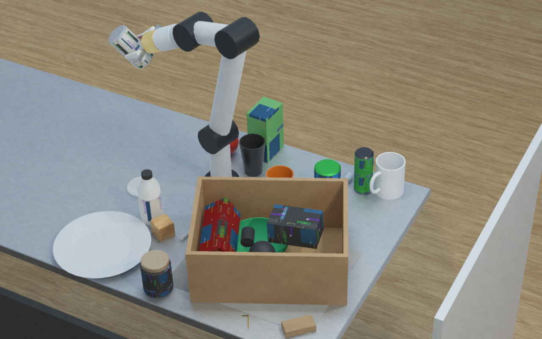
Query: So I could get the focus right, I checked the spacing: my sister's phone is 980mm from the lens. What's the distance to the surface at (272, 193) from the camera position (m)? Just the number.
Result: 2.9
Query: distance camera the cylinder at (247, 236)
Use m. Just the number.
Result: 2.75
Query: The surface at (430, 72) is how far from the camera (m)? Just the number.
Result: 4.91
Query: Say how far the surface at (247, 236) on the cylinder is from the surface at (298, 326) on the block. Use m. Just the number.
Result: 0.26
